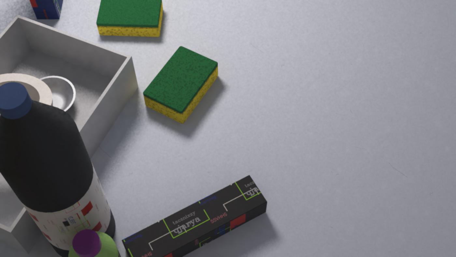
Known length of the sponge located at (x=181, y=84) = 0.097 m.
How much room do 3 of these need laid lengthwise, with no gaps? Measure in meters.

0.291 m.

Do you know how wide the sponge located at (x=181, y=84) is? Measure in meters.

0.066 m.

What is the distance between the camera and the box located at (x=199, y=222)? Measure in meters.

0.65 m.

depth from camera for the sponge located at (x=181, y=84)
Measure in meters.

0.753 m.

